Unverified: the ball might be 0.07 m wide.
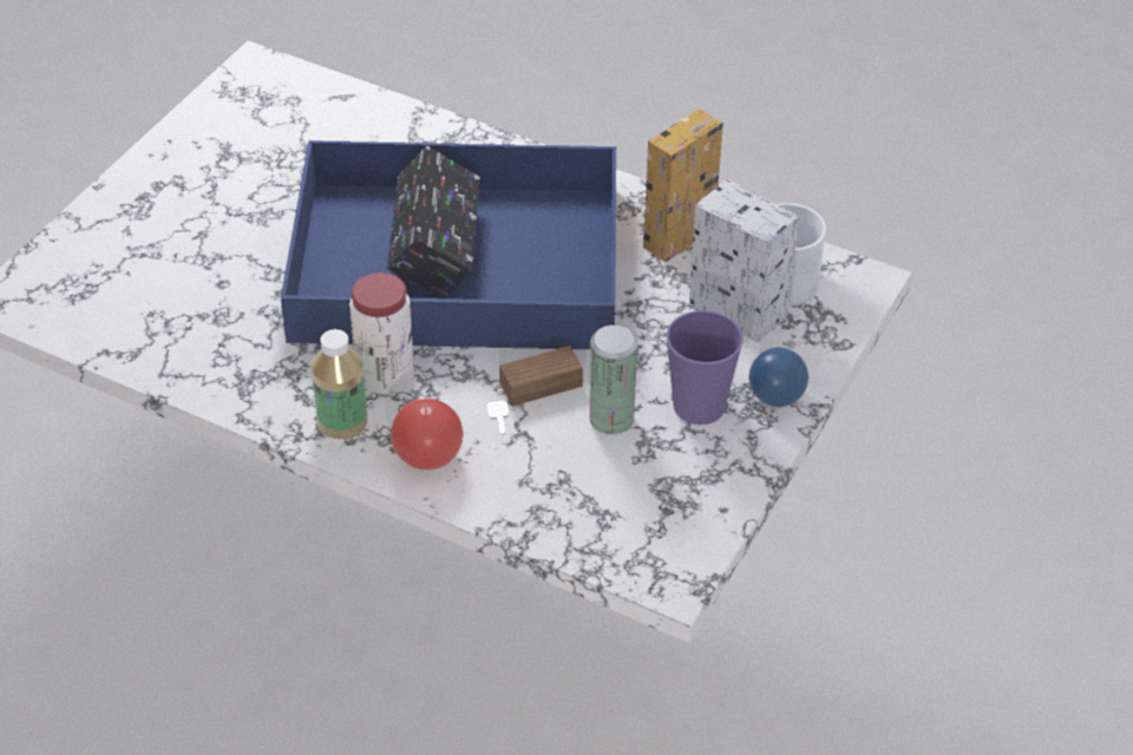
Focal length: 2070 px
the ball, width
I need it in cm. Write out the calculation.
Depth ≈ 241.6 cm
Edge pixels: (748, 376), (809, 376)
Size in the image = 809 − 748 = 61 px
True size = depth × size in the image / focal length = 241.6 × 61 / 2070 = 7.1 cm
